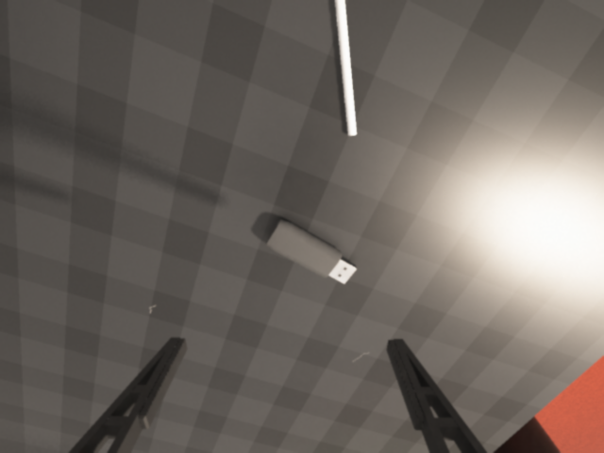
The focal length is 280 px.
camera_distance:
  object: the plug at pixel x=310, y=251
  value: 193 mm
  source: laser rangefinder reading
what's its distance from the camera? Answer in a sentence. The z-distance from the camera to the plug at pixel x=310, y=251 is 193 mm.
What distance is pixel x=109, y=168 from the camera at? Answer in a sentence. Pixel x=109, y=168 has a depth from the camera of 185 mm.
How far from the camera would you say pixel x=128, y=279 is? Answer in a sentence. In camera coordinates, pixel x=128, y=279 has a depth of 221 mm.
